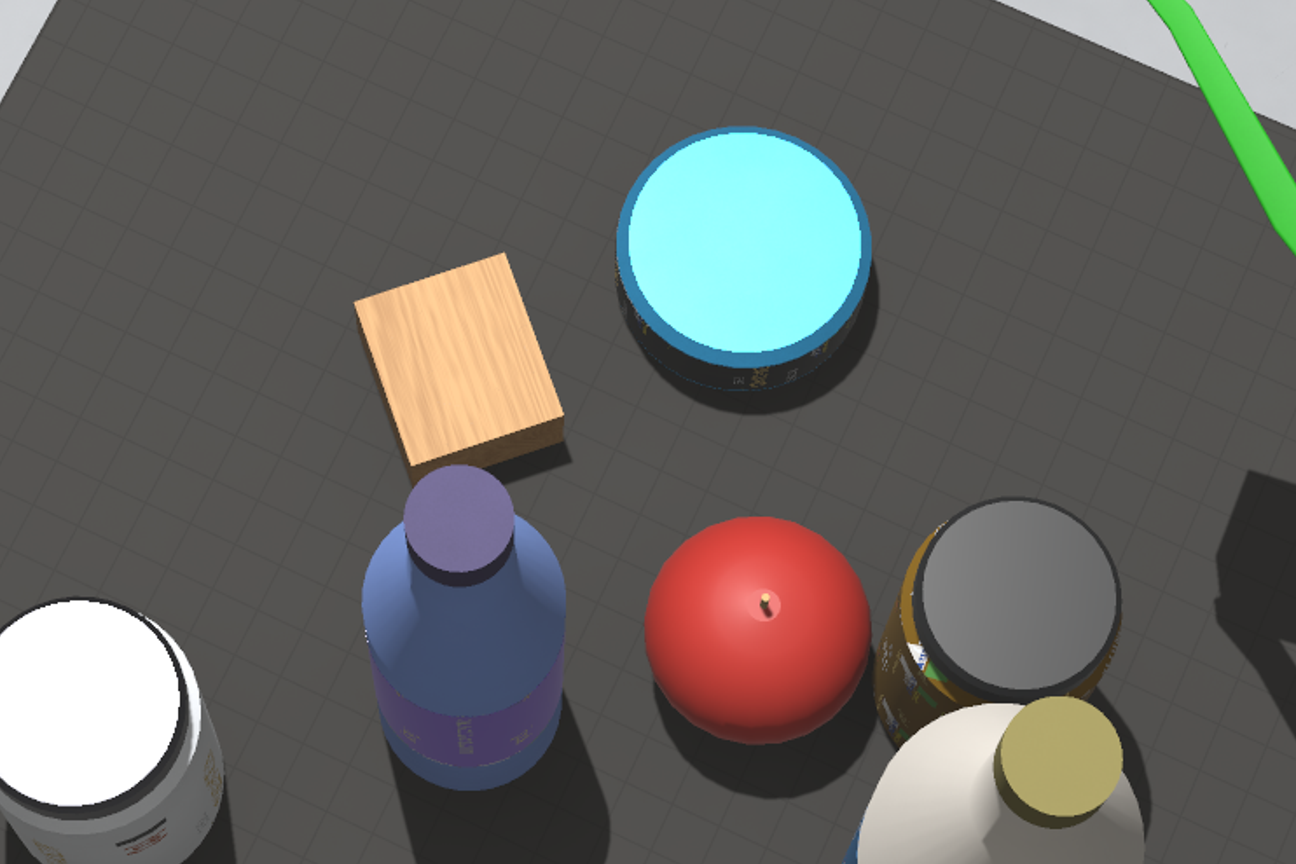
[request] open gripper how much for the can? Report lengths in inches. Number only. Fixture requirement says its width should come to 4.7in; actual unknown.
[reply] 3.3
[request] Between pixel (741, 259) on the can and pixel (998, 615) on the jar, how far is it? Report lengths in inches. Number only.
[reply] 7.2
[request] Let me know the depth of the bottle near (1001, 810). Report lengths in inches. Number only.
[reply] 38.2
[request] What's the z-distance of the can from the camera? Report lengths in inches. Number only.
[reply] 50
